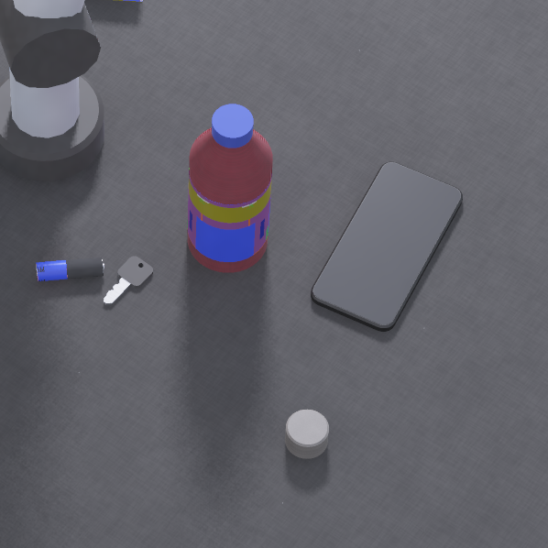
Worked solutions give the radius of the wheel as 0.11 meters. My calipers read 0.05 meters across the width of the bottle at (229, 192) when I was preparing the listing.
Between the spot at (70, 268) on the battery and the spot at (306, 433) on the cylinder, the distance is 0.19 meters.
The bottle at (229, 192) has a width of 0.05 meters.
